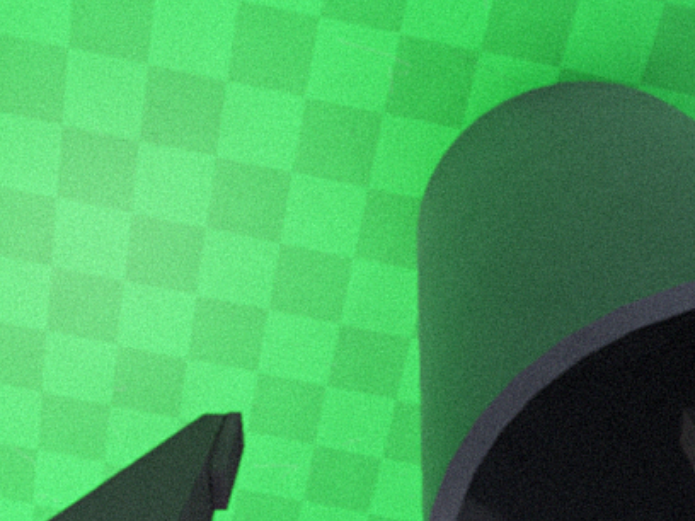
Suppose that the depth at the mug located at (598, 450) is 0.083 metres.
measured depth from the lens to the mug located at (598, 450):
0.083 metres
